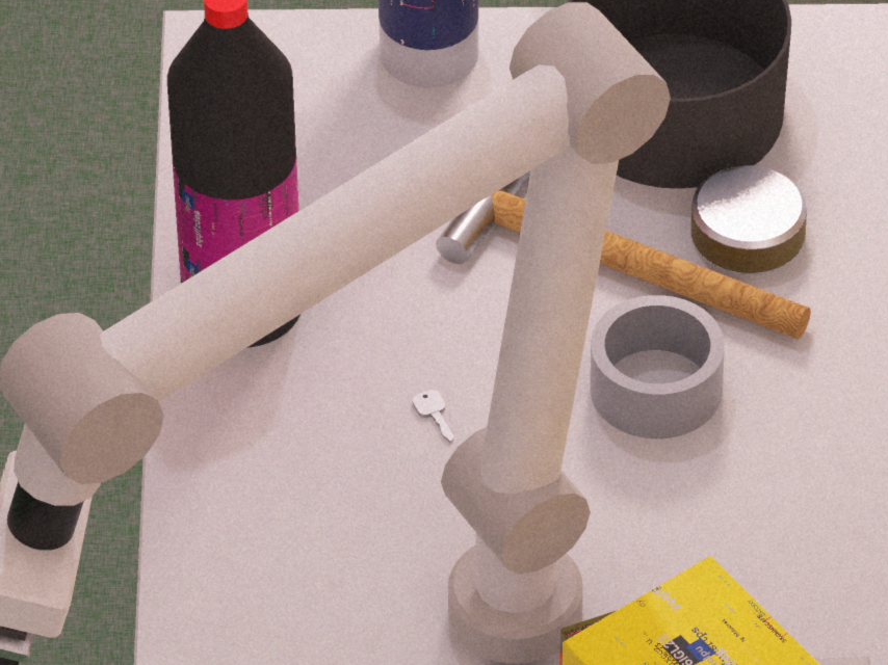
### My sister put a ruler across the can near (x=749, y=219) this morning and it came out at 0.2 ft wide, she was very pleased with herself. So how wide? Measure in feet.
According to the information above, 0.2 ft.

